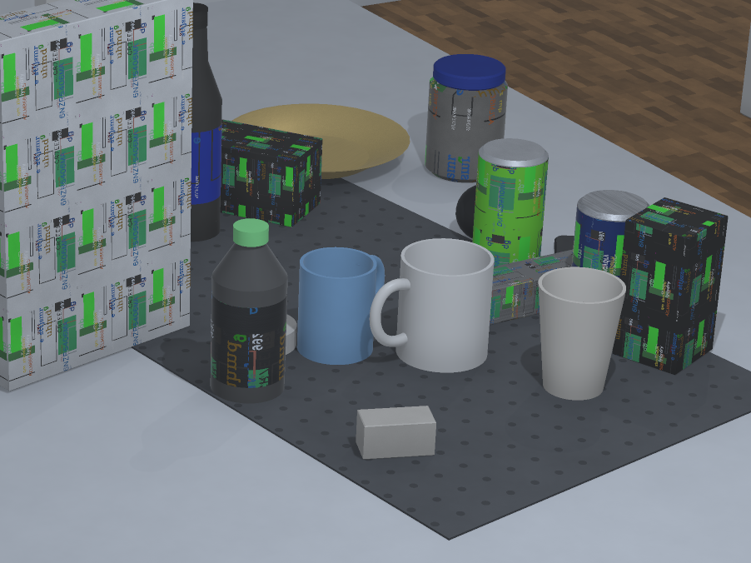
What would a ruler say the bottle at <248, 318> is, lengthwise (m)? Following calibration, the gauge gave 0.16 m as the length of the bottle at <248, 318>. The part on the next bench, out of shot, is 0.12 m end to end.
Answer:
0.16 m.
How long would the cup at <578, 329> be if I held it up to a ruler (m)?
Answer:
0.12 m.
